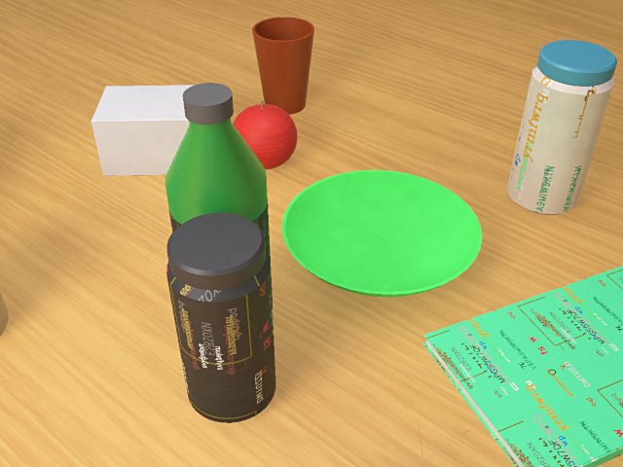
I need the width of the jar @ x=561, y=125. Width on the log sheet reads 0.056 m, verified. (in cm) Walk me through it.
True size ≈ 5.6 cm, as given
So the width is 5.6 cm.
